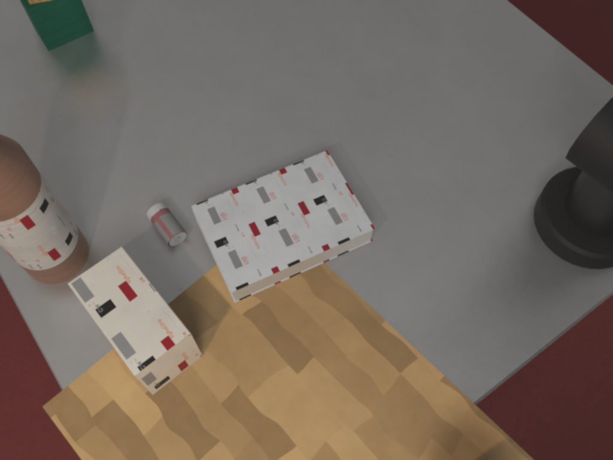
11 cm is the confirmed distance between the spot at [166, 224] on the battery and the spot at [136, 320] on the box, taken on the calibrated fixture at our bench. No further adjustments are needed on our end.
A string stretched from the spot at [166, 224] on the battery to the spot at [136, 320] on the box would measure 11 cm.
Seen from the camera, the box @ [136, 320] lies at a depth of 46.7 cm.
